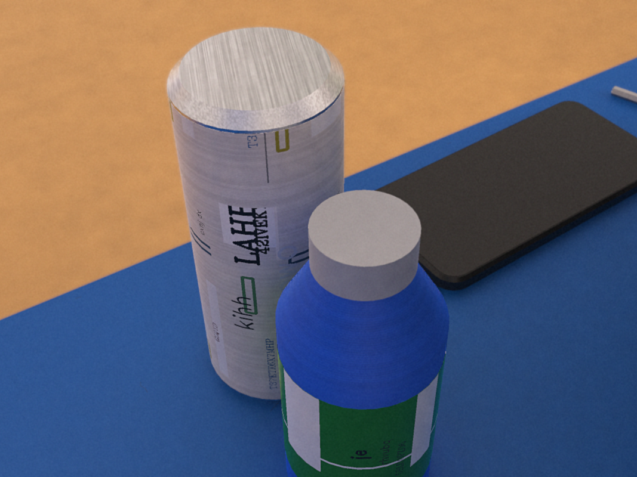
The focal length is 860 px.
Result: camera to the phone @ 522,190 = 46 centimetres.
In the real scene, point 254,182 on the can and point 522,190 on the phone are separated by 22 centimetres, point to point.
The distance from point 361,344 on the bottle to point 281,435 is 11 centimetres.
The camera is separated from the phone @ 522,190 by 46 centimetres.
